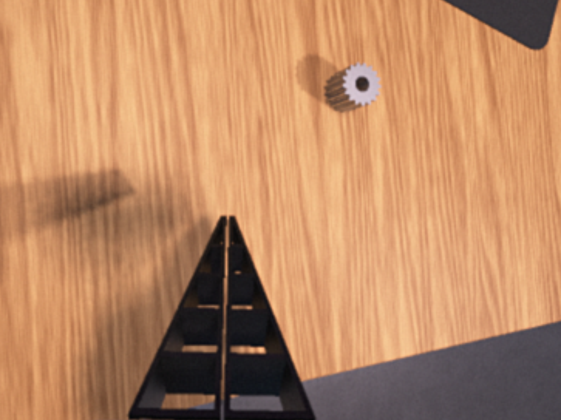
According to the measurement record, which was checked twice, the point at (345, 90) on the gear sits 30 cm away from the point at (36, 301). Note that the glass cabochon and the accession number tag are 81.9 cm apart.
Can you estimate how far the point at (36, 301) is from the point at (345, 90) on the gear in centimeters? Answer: 30
